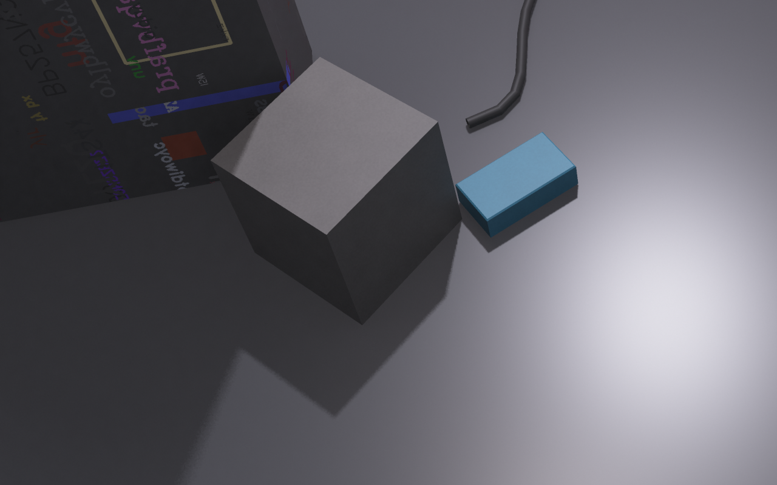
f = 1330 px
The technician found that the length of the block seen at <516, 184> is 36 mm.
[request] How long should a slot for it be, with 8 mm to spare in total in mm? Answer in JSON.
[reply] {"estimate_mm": 44}
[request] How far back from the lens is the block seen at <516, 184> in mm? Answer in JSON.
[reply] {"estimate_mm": 427}
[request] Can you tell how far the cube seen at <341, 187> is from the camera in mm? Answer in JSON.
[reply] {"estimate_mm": 388}
